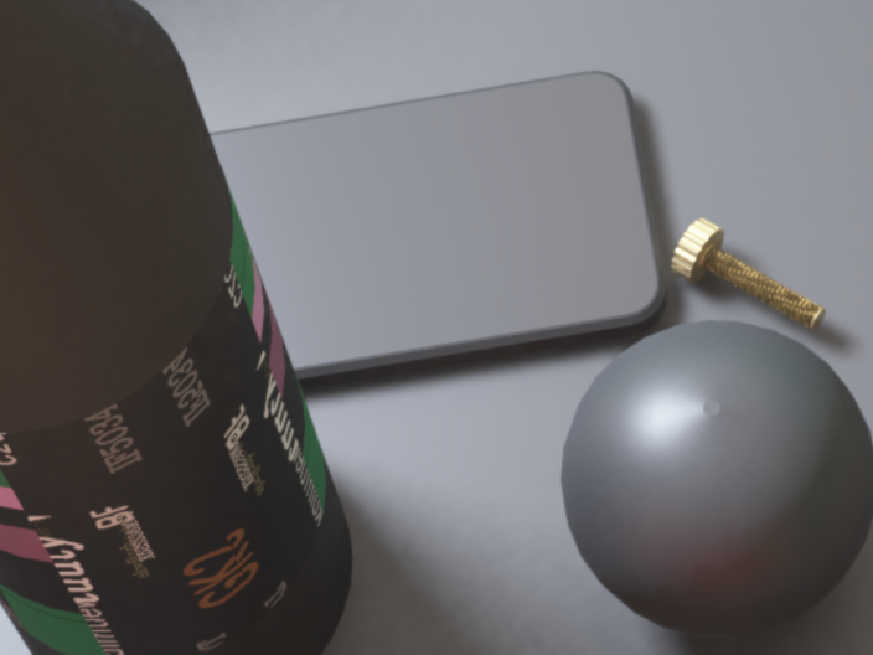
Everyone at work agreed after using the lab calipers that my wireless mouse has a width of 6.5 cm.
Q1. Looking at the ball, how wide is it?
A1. 6.5 cm

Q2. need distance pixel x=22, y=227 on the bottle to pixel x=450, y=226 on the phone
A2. 22.7 cm

